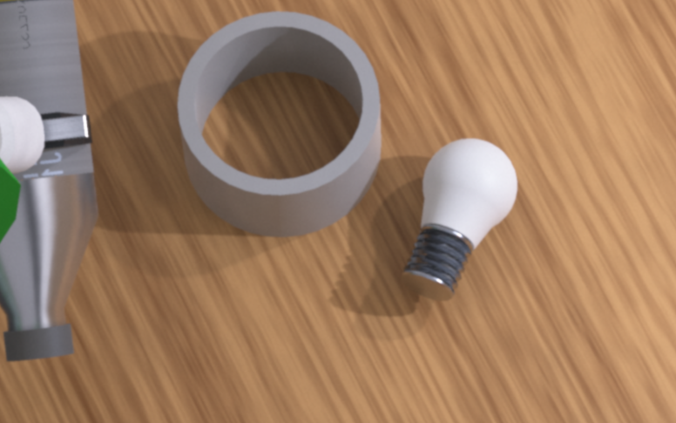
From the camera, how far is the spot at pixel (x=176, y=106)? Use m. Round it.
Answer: The depth is 1.8 m.
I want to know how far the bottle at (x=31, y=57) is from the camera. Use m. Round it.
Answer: Roughly 1.7 m from the viewpoint.
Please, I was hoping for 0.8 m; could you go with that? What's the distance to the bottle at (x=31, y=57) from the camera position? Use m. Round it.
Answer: It's roughly 1.7 m from the lens.
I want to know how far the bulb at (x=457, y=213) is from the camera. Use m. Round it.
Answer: I'd say 1.7 m.
